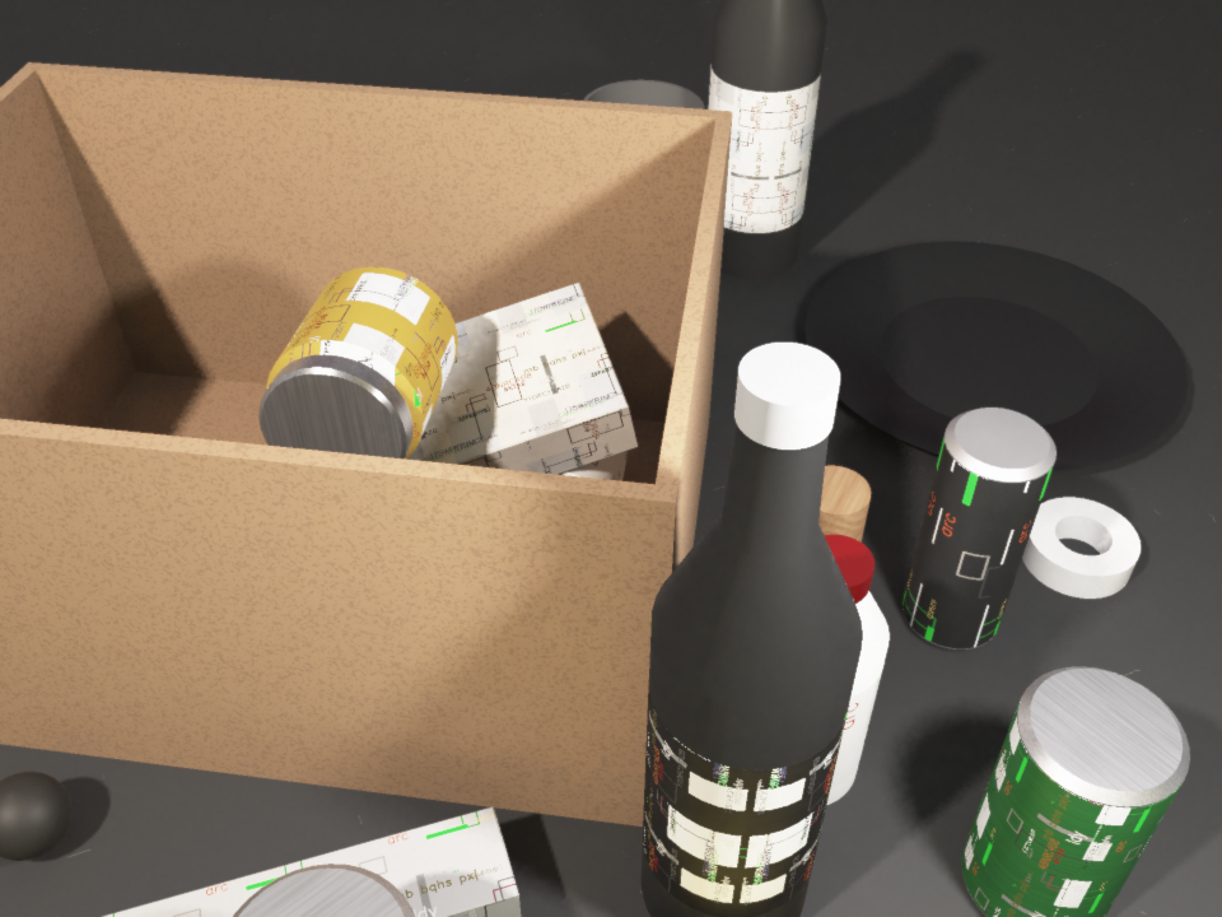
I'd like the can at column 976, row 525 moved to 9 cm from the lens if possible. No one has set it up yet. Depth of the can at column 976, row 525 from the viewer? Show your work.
Actual size ≈ 5.2 cm
Opposite edges: (924, 515), (1027, 541)
Size in pixels = √((1027 − 924)² + (541 − 515)²) = 106 px
Focal length ≈ 1230 px
Distance = focal length × actual size / size in pixels = 1230 × 5.2 / 106 = 60.3 cm
